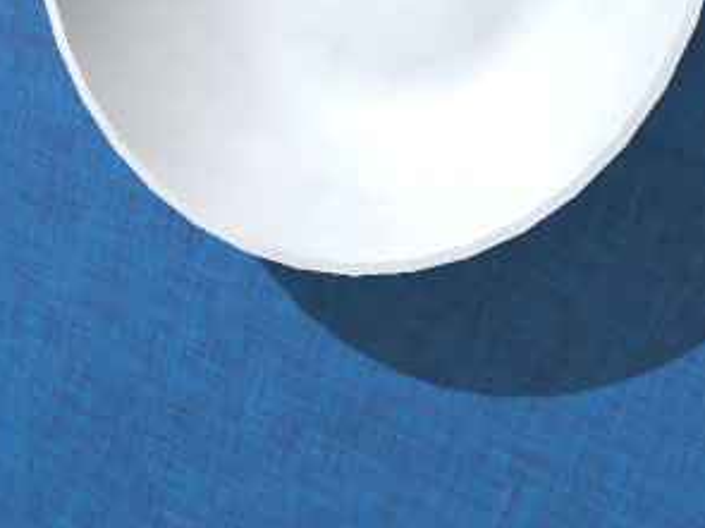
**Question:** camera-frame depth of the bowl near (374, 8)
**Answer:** 34.9cm

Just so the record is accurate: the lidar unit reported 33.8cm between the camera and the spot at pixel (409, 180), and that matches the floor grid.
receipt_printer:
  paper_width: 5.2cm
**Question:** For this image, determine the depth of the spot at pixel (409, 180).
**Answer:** 33.8cm

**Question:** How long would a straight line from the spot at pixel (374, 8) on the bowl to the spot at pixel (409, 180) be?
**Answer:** 4.7cm

